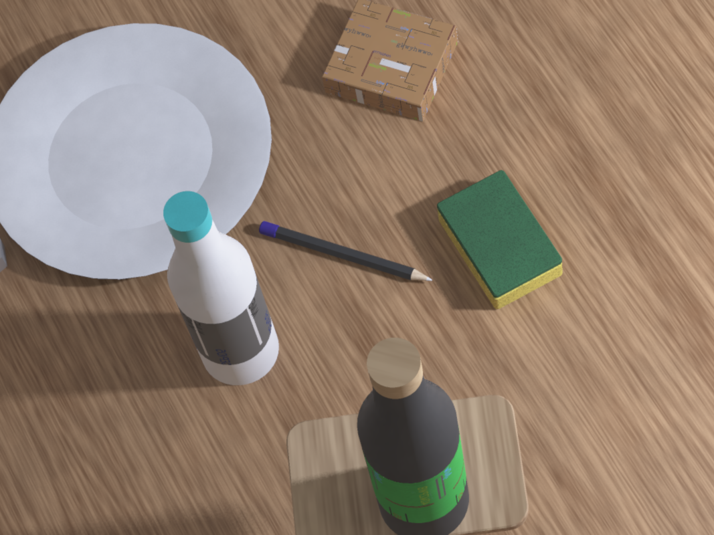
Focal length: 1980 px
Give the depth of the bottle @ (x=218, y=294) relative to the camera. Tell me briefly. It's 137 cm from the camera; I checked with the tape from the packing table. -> That's given as 137 cm.
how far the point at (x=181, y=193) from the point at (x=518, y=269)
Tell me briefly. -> I get 30 cm.
